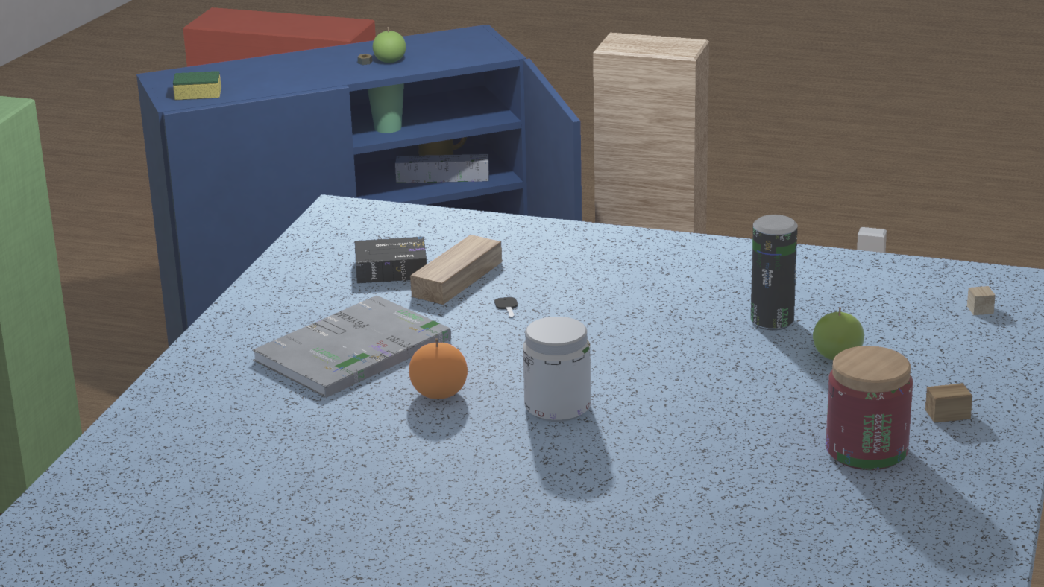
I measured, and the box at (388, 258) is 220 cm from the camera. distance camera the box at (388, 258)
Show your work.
Depth = 220.0 cm (your figure)
Answer: 220.0 cm
